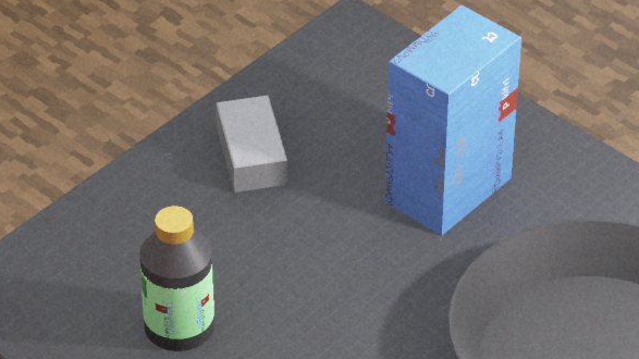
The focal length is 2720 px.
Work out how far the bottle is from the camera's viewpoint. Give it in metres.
2.18 m
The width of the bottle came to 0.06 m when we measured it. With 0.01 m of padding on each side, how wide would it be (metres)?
0.08 m
